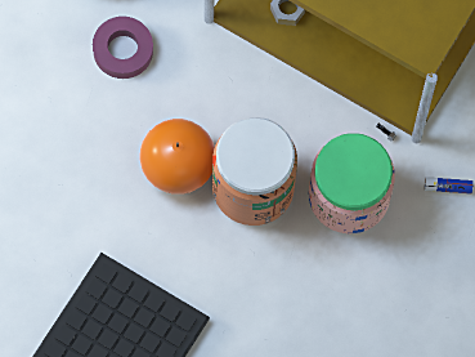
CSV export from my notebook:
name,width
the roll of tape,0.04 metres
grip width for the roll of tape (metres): 0.04
